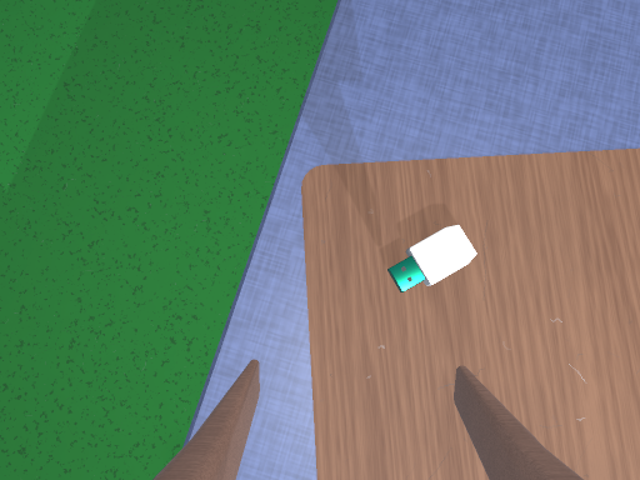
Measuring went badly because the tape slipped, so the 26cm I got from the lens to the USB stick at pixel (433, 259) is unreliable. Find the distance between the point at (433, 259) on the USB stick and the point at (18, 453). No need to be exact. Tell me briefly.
Roughly 128cm in a straight line.
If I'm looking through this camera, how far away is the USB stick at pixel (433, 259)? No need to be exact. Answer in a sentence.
That's 18cm.
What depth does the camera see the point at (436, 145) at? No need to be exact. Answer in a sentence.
The camera is 20cm from the point at (436, 145).
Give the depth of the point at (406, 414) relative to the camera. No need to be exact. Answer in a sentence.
The camera is 18cm from the point at (406, 414).
